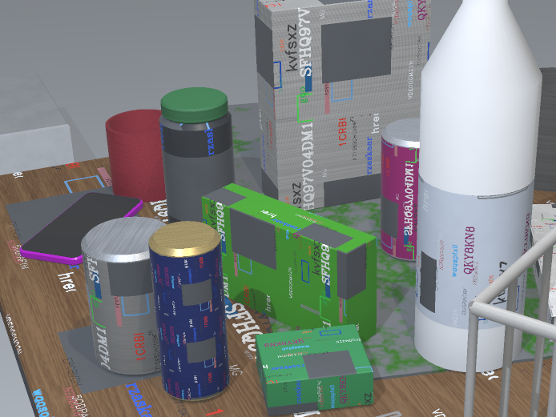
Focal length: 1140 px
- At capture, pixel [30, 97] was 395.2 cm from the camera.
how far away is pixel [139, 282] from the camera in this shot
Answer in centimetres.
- about 114.5 cm
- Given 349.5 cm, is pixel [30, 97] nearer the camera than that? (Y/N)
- N
